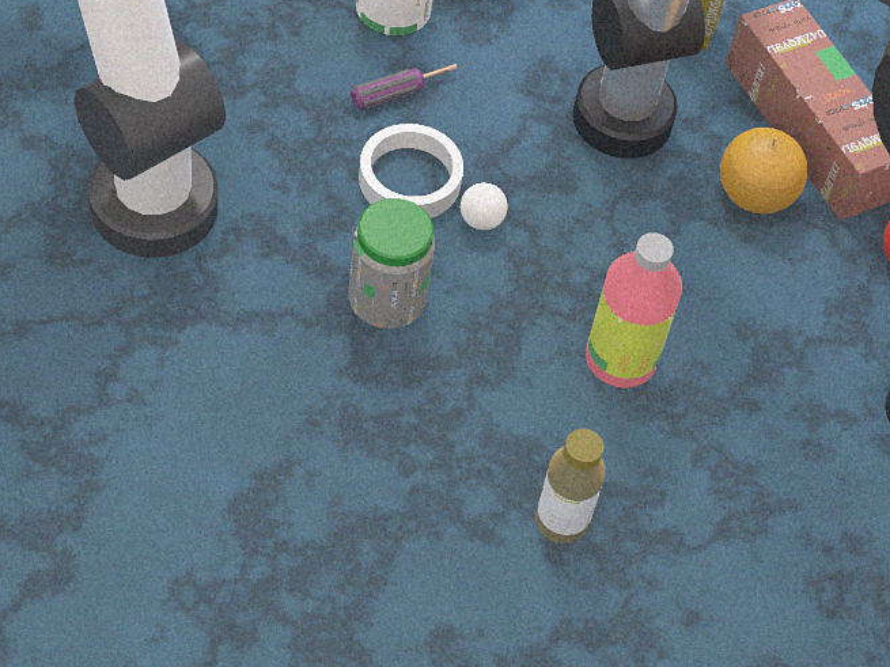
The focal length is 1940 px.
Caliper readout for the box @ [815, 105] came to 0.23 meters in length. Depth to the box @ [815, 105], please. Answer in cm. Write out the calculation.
Real size = 23.0 cm (given)
Edges: (750, 12), (888, 202)
Apparent size = sqrt((888 - 750)**2 + (202 - 12)**2) = 235 px
Depth = focal length * real size / apparent size = 1940 * 23.0 / 235 = 189.9 cm
